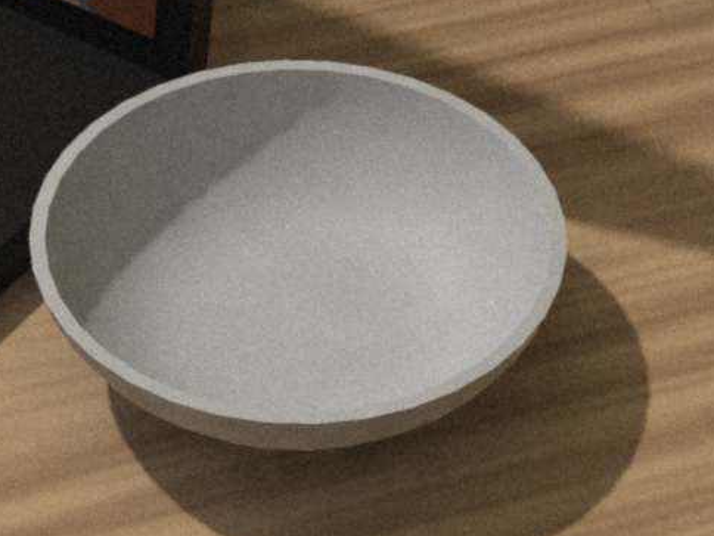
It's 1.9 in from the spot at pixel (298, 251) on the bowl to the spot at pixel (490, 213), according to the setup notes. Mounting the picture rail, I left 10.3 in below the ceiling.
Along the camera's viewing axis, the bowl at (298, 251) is 27.8 in out.
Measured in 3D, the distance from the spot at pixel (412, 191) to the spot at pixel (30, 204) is 3.7 in.
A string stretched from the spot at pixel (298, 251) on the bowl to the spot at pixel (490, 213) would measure 1.9 in.
